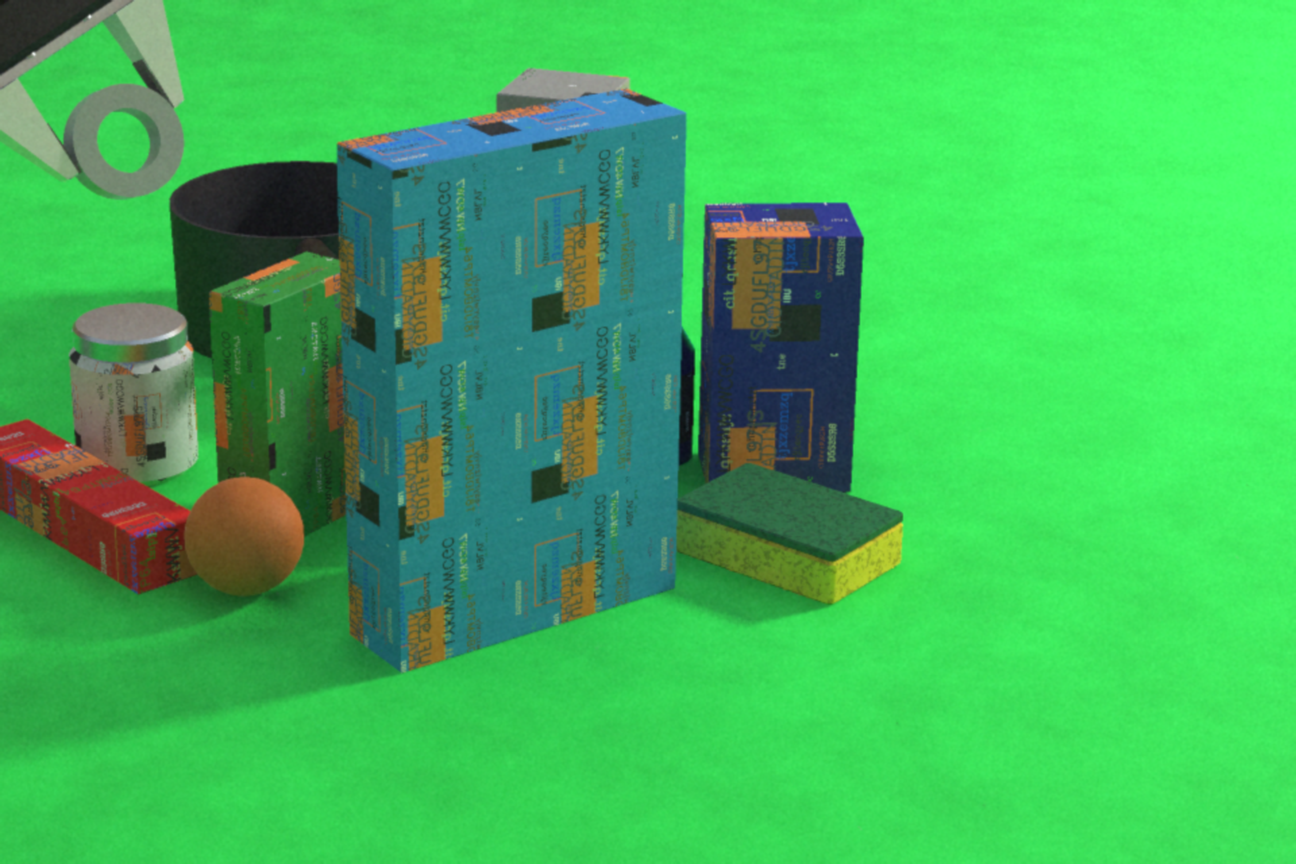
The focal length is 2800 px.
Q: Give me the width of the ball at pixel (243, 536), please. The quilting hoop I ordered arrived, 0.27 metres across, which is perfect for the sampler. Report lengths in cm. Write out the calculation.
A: Distance ≈ 155.8 cm
Edges: (185, 536), (303, 536)
Apparent span = 303 - 185 = 118 px
Real span = distance · apparent span / focal length = 155.8 · 118 / 2800 = 6.6 cm
